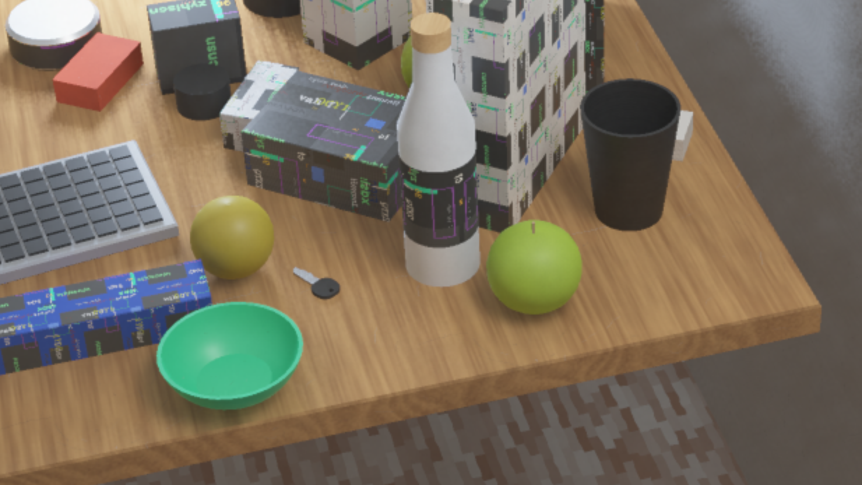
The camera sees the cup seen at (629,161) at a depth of 5.7 ft.
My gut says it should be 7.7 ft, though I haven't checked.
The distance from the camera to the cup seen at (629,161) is 5.7 ft.
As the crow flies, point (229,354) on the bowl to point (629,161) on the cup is 1.1 ft.
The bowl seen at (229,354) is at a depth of 5.4 ft.
